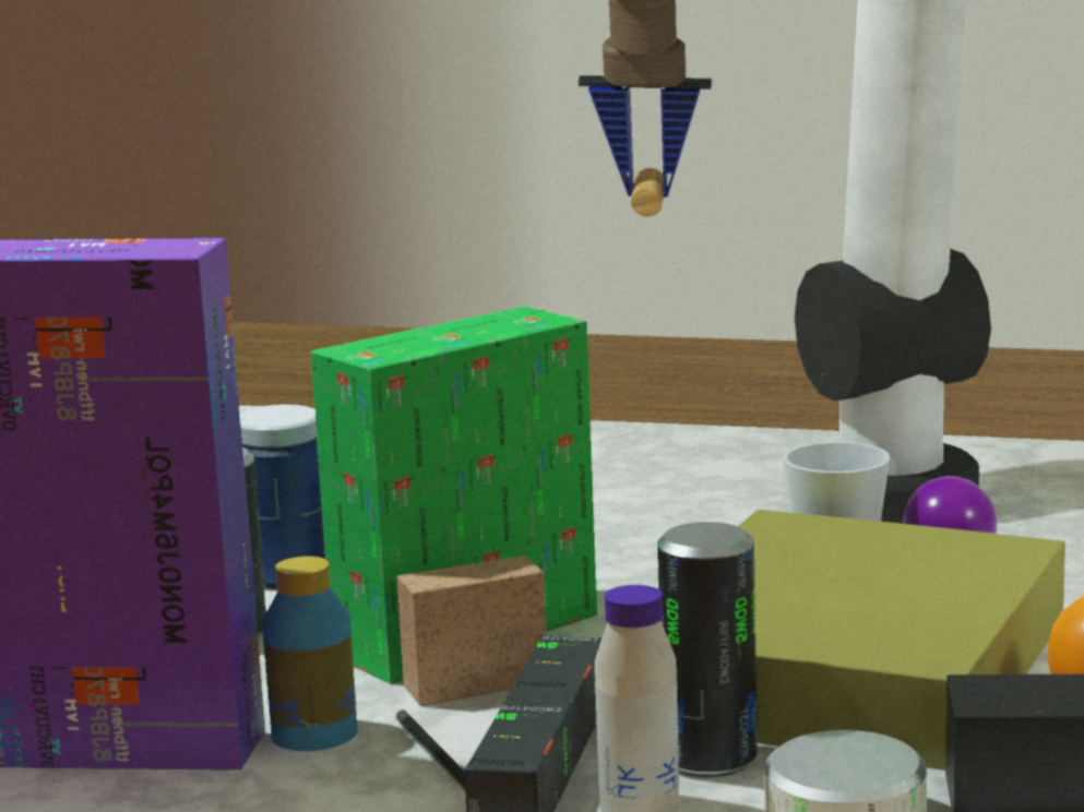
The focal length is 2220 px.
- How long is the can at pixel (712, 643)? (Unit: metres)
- 0.14 metres
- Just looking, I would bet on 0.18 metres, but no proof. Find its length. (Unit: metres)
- 0.14 metres
